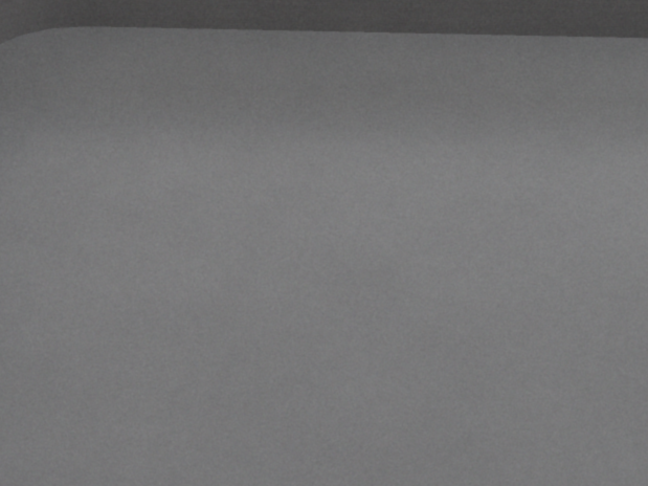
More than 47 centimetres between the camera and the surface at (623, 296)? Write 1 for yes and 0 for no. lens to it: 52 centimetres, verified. 1
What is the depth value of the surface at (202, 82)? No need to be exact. 58 centimetres
